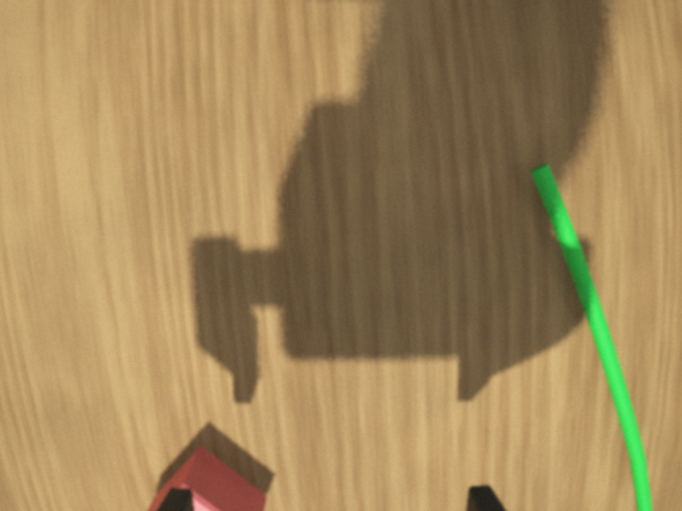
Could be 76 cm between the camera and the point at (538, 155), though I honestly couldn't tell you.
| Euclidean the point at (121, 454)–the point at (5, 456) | 5 cm |
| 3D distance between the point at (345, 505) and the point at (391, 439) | 3 cm |
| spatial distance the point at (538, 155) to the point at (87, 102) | 14 cm |
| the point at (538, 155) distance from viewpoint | 17 cm |
